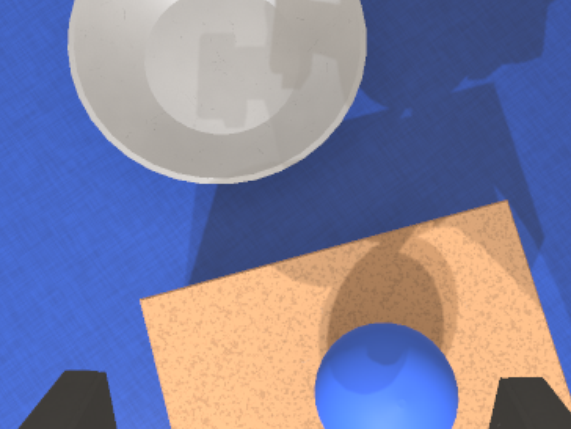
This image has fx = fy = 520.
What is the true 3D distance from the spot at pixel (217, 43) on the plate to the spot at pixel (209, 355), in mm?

179

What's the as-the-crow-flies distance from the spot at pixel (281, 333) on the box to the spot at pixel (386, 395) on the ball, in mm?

53

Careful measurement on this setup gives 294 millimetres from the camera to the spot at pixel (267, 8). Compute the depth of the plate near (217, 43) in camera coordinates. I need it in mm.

289

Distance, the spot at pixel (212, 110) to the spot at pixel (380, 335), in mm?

174

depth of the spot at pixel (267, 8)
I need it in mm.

294

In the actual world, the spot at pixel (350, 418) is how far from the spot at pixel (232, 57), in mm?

210

